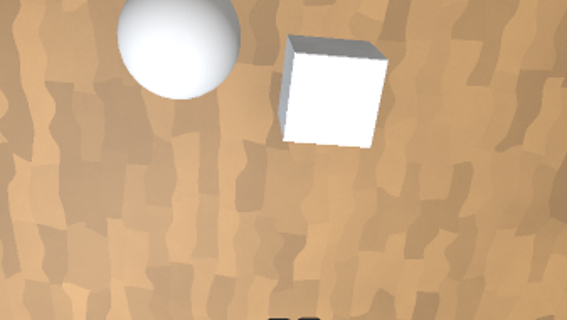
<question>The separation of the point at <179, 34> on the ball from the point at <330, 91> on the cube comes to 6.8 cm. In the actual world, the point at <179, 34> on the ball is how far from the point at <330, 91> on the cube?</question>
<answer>6.8 cm</answer>
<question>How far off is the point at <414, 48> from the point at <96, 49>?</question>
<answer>approx. 15.1 cm</answer>
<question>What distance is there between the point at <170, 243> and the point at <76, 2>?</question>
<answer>approx. 13.4 cm</answer>
